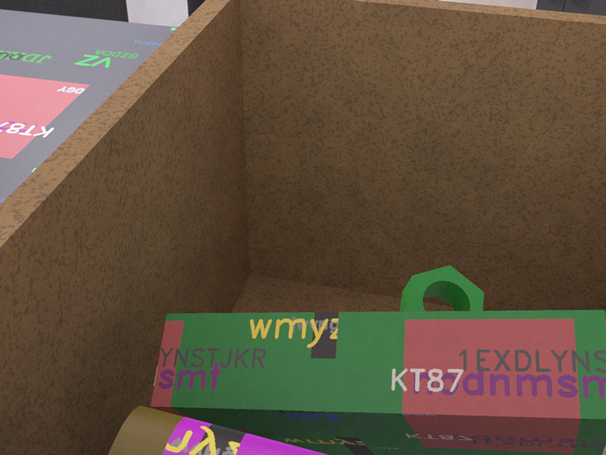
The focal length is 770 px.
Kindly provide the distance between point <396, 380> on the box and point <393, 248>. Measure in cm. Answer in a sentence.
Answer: That's roughly 26.9 centimeters.
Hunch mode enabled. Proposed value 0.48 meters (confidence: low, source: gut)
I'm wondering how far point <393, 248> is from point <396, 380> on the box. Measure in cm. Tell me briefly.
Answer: About 26.9 centimeters.
